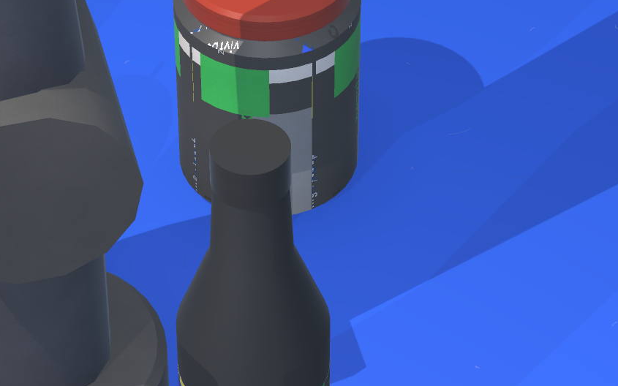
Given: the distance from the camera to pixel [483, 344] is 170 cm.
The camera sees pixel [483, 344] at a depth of 170 cm.
